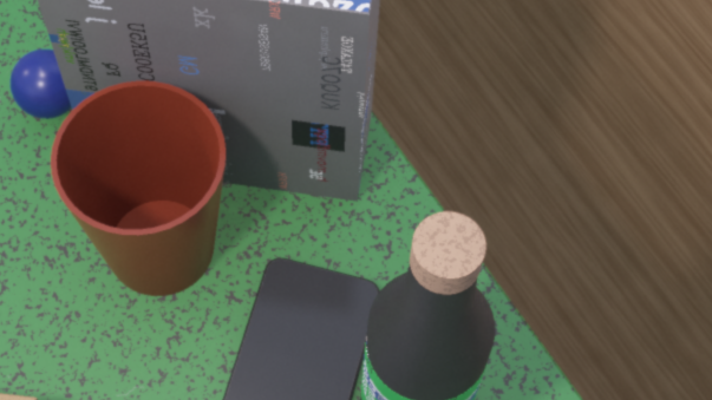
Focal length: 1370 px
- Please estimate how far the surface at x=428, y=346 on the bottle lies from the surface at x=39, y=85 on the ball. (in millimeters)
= 327
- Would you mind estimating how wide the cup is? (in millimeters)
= 88
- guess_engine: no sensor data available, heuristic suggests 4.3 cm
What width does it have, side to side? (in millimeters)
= 88
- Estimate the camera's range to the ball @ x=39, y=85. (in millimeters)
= 816
